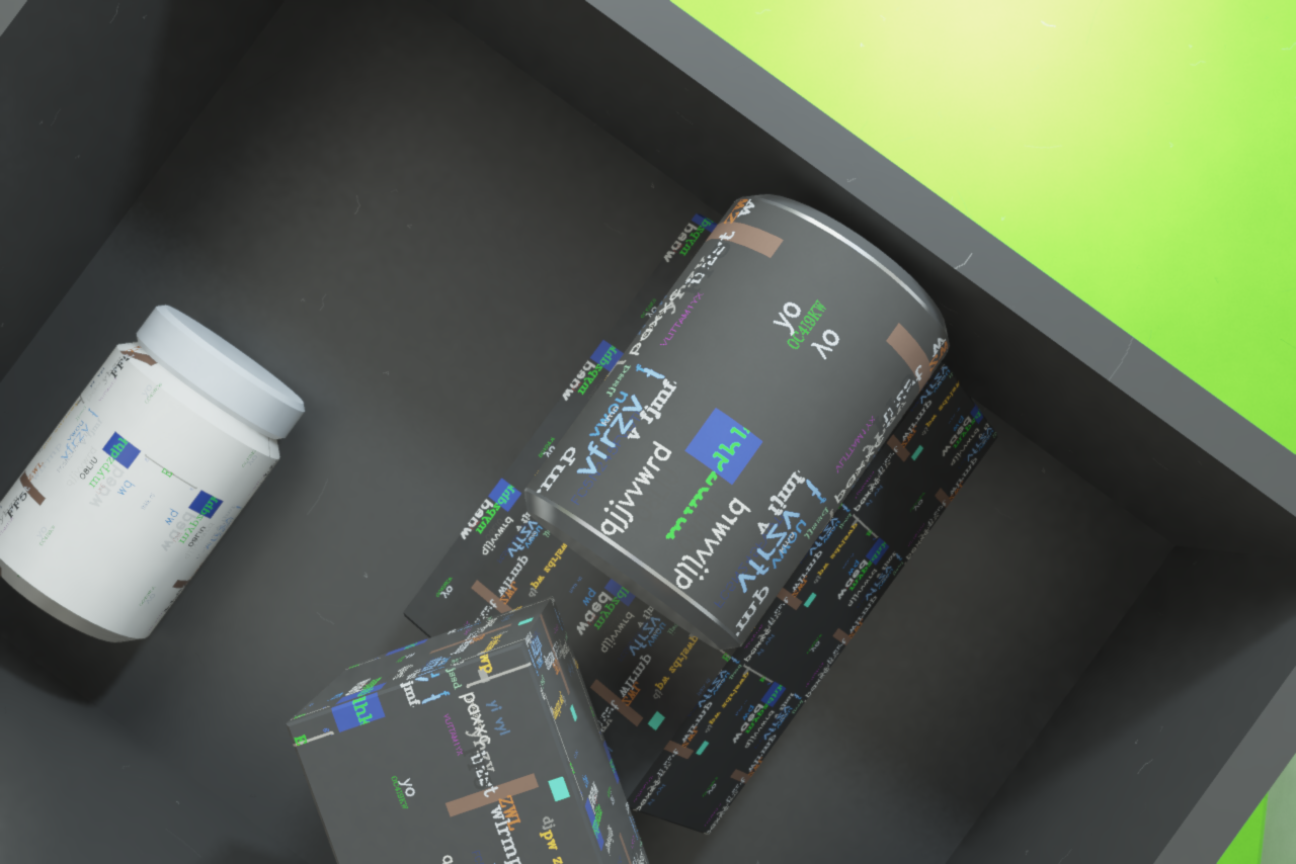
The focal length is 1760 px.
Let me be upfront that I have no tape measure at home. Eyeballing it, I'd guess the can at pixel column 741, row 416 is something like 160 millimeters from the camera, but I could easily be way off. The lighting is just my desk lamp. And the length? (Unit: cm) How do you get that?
Depth ≈ 46.7 cm
Edges: (621, 584), (866, 241)
Size in pixels = √((866 − 621)² + (584 − 241)²) = 422 px
Actual size = depth × size in pixels ÷ focal length = 46.7 × 422 ÷ 1760 = 11.2 cm
